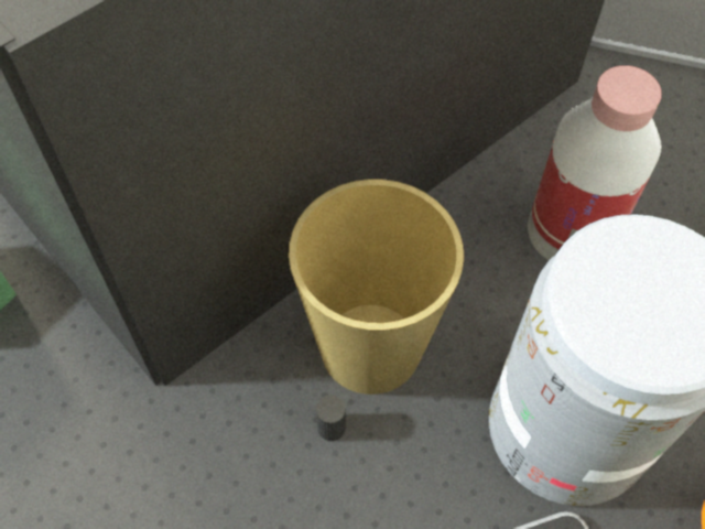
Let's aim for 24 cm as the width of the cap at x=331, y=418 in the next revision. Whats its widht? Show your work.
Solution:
Distance ≈ 44.7 cm
Edges: (317, 418), (345, 418)
Apparent span = 345 − 317 = 28 px
Focal length ≈ 890 px
Real span = distance × apparent span ÷ focal length = 44.7 × 28 ÷ 890 = 1.4 cm
